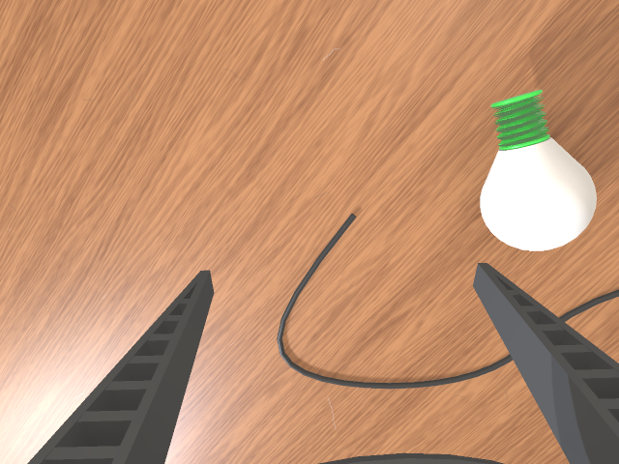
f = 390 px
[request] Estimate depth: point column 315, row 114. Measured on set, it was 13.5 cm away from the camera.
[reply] 13.5 cm
